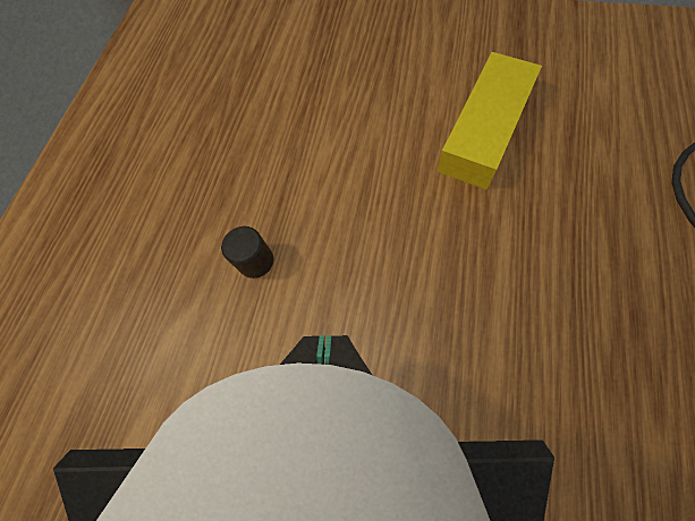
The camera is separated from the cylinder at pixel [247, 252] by 19.4 centimeters.
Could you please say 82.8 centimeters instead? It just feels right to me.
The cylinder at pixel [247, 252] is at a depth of 19.4 centimeters.
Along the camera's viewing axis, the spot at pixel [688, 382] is 17.7 centimeters out.
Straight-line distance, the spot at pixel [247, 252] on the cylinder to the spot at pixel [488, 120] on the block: 15.9 centimeters.
